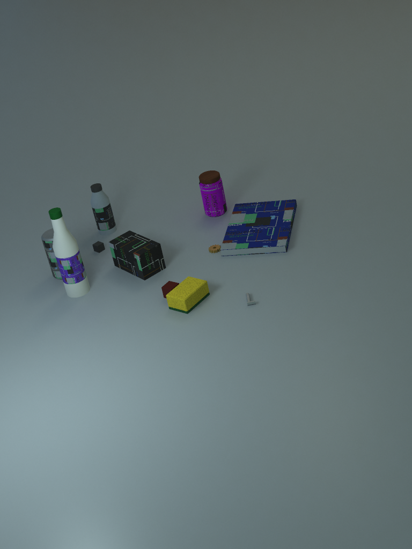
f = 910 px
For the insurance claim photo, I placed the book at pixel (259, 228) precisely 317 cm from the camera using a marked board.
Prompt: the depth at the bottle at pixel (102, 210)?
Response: 334 cm

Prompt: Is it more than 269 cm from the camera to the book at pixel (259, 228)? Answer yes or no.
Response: yes

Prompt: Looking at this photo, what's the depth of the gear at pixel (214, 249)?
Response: 313 cm

